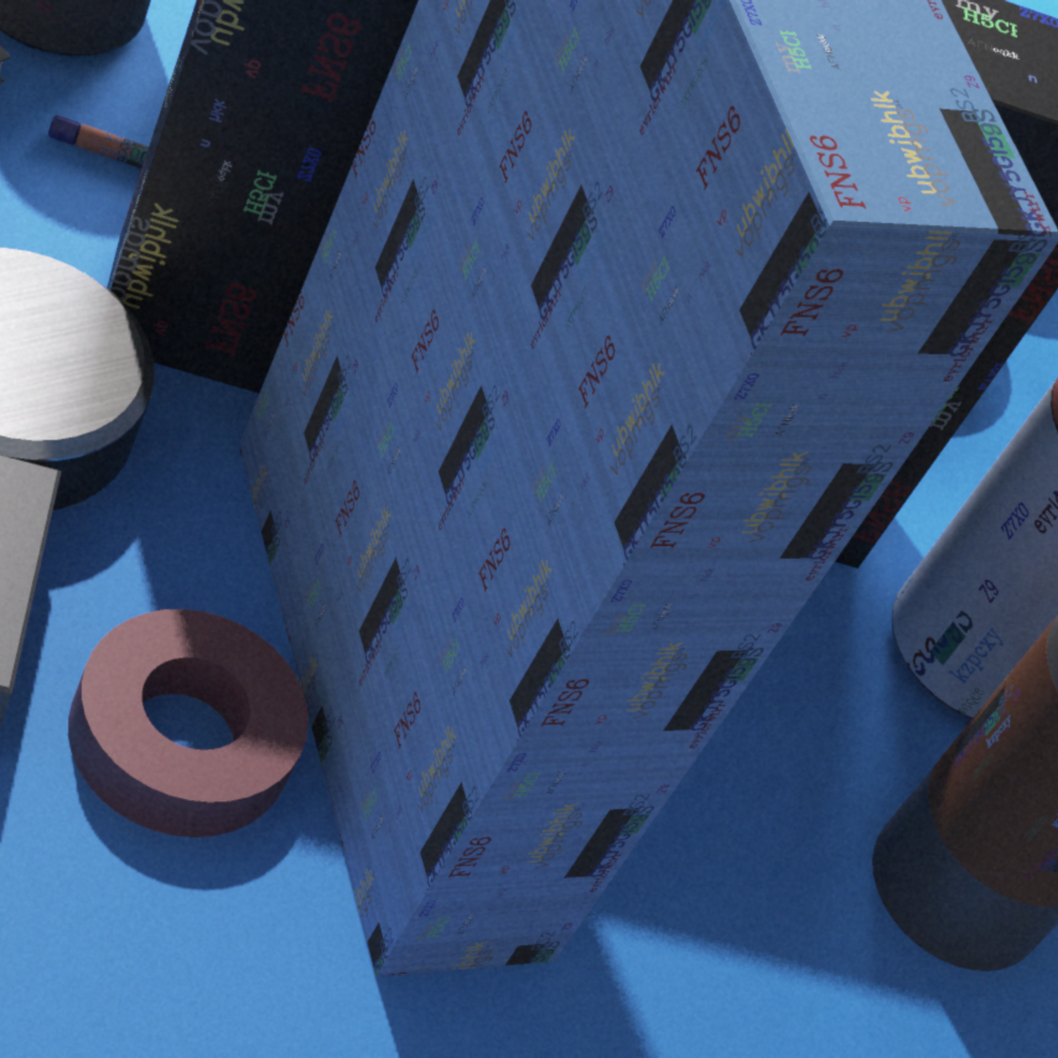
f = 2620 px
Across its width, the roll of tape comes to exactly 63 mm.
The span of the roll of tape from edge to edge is 63 mm.
